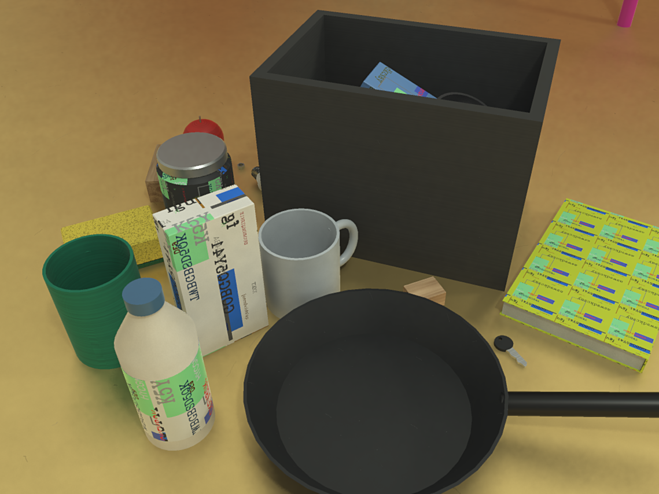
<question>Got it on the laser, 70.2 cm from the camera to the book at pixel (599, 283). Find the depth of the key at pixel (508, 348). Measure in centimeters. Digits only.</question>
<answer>65.7</answer>
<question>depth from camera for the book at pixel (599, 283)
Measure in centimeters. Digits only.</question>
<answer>70.2</answer>
